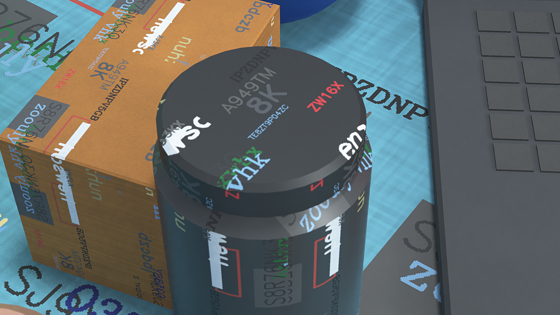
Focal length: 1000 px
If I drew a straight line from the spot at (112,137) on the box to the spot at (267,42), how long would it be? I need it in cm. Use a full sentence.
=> Between the spot at (112,137) on the box and the spot at (267,42), the distance is 8.6 cm.
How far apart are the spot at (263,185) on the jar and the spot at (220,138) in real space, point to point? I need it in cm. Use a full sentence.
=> Taking depth into account, the spot at (263,185) on the jar and the spot at (220,138) are 2.3 cm apart.
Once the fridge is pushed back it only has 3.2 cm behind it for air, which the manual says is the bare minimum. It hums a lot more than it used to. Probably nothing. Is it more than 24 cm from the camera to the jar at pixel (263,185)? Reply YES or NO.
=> YES
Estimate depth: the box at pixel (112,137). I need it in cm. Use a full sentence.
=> Measured from the camera, the box at pixel (112,137) is 36.4 cm away.
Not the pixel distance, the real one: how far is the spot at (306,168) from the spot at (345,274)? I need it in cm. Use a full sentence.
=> The straight-line distance between the spot at (306,168) and the spot at (345,274) is 5.6 cm.
